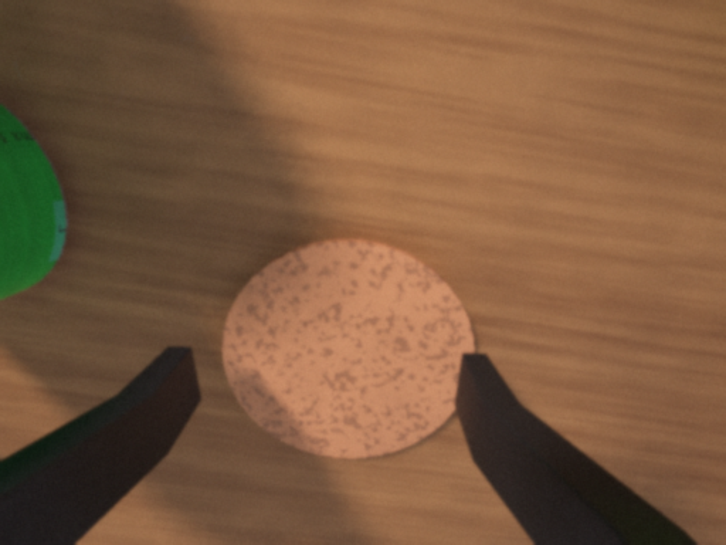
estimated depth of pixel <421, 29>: 10 cm
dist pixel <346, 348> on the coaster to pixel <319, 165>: 7 cm
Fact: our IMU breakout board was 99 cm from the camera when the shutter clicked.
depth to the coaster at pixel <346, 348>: 13 cm
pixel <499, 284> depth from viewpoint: 13 cm
